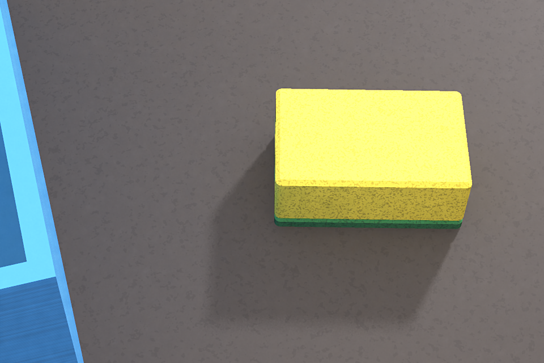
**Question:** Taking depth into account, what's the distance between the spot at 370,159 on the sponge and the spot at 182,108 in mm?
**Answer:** around 114 mm

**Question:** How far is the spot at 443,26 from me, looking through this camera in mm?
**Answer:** around 625 mm

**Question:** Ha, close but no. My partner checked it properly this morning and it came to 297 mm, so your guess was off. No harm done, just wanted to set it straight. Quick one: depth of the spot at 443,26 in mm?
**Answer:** 297 mm

